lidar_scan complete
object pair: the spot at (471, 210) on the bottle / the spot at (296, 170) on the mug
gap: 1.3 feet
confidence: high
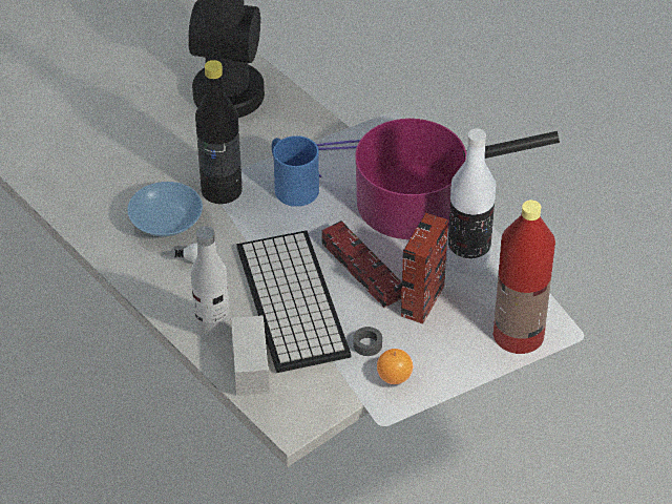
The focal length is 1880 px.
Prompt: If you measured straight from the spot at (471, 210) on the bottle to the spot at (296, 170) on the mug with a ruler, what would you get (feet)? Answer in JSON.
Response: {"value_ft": 1.3}

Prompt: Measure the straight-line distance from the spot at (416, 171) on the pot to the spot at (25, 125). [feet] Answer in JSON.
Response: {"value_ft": 2.8}

